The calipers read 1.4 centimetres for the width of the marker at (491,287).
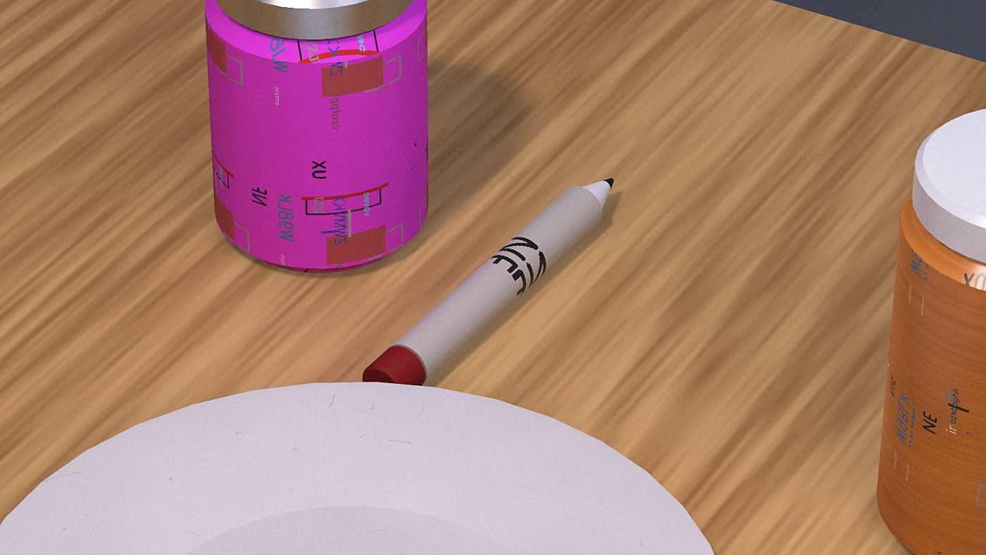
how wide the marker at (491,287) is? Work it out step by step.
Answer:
Real span = 1.4 cm (your figure)
No estimate is needed, so the answer is 1.4 cm.
